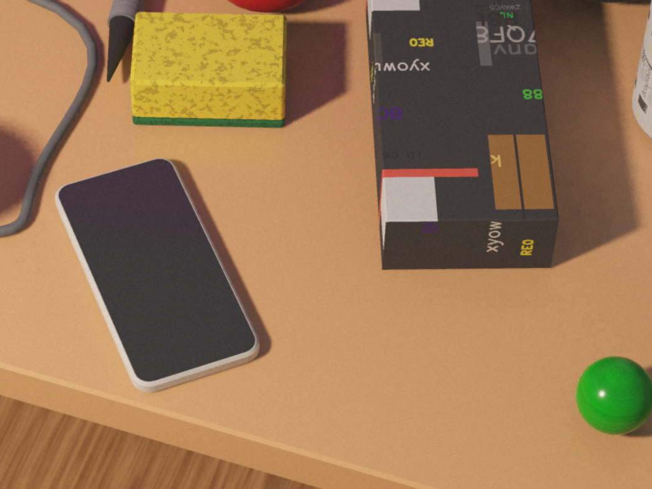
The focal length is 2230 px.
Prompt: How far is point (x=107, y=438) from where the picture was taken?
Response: 75.2 inches

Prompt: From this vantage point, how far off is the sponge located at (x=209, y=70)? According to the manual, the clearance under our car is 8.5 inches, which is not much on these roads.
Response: 48.7 inches

